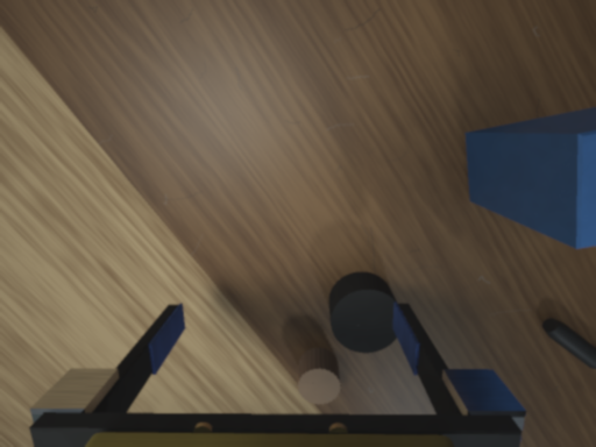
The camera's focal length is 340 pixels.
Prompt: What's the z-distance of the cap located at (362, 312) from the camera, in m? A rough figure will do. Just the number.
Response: 0.17

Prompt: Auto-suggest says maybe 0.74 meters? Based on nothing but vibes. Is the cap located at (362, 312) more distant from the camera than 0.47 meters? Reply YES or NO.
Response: NO

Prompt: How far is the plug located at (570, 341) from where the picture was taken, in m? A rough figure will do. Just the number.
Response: 0.18

